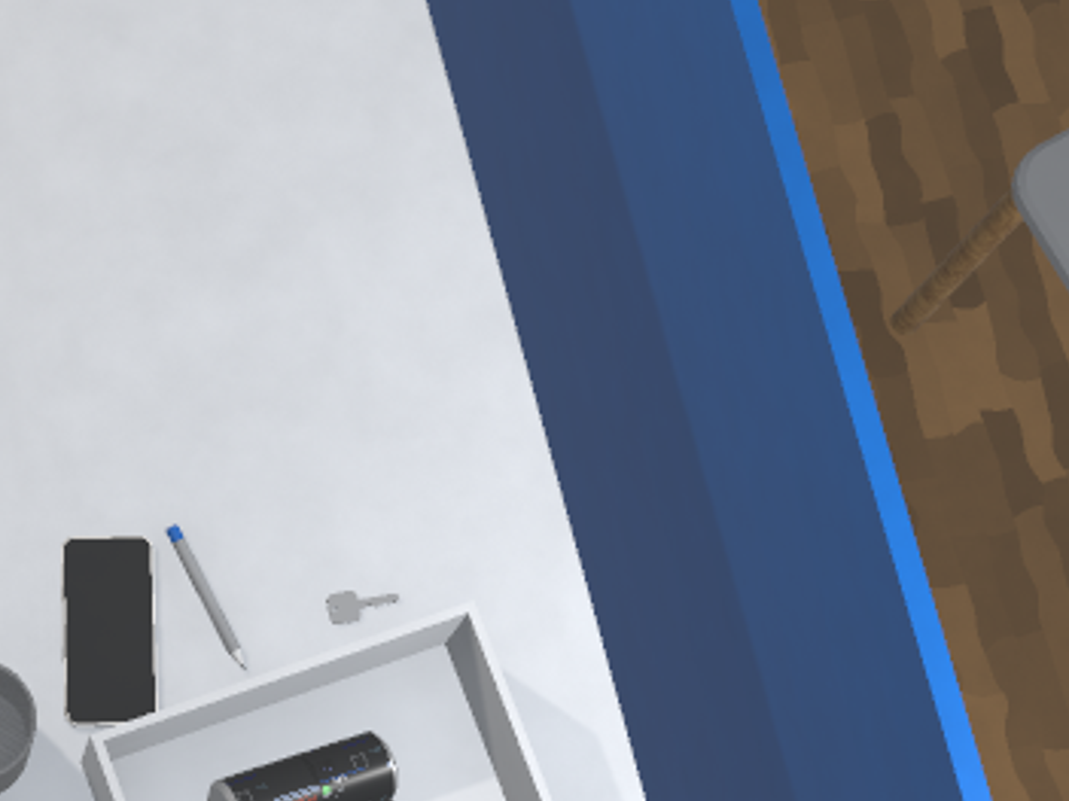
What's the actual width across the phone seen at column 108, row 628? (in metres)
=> 0.07 meters, roughly.
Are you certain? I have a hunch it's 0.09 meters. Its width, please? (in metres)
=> roughly 0.07 meters
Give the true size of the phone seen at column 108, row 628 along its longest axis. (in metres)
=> 0.14 meters, roughly.
